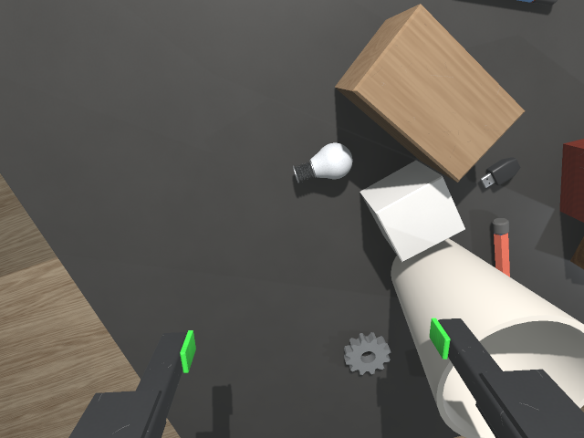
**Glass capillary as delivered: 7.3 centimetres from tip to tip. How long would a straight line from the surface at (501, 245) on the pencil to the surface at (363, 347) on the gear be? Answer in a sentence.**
The distance from the surface at (501, 245) on the pencil to the surface at (363, 347) on the gear is 12.8 centimetres.

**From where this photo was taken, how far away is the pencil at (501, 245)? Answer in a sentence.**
Measured from the camera, the pencil at (501, 245) is 25.5 centimetres away.

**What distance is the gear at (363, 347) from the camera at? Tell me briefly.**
The depth of the gear at (363, 347) is 28.5 centimetres.

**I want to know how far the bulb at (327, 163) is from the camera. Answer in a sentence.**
The range from the camera to the bulb at (327, 163) is 21.5 centimetres.

